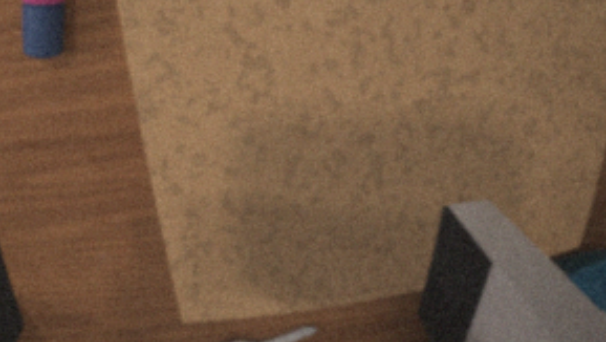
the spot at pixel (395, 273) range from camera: 11 centimeters
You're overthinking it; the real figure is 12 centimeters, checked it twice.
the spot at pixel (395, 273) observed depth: 12 centimeters
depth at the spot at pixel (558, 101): 11 centimeters
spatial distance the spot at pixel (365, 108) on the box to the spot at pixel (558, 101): 5 centimeters
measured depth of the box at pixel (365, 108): 10 centimeters
